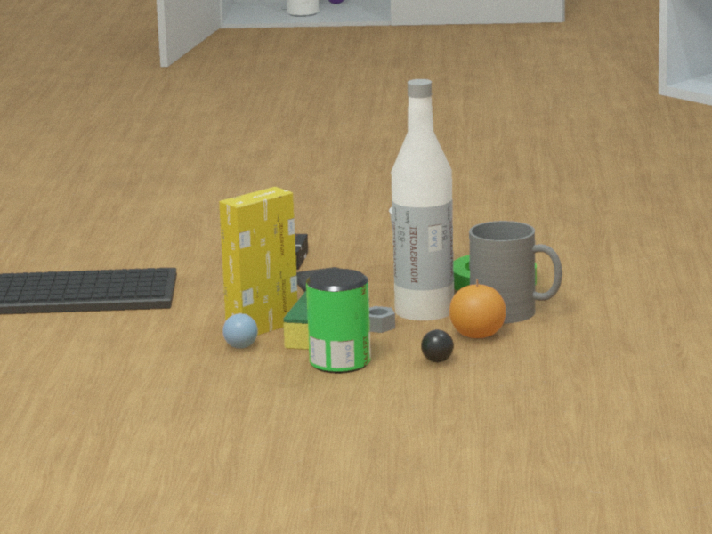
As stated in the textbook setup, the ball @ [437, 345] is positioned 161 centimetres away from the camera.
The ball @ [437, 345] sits 161 centimetres from the camera.
